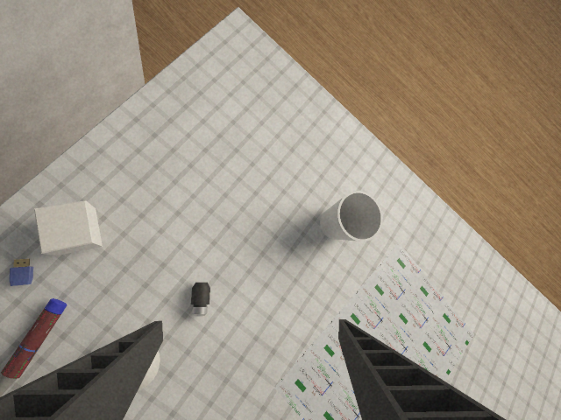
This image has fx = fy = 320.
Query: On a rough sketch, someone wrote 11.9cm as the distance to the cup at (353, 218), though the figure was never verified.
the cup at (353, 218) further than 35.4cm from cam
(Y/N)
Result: Y.
